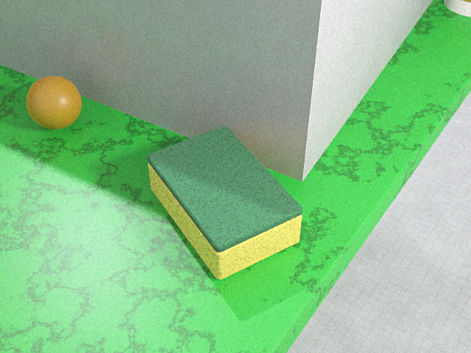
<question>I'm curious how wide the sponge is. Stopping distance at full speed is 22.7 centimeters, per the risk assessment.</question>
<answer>I'd estimate 7.2 centimeters.</answer>
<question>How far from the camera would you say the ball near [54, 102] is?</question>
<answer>Looks like 49.5 centimeters.</answer>
